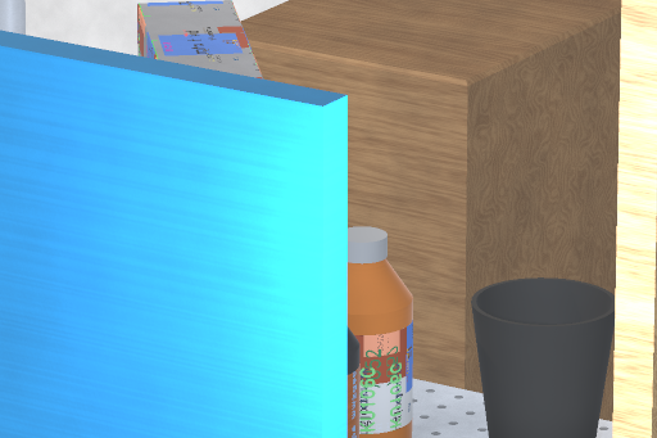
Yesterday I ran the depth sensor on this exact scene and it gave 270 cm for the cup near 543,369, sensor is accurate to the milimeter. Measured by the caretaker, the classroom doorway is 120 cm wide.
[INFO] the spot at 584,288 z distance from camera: 275 cm
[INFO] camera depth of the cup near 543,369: 270 cm
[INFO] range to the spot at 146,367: 207 cm
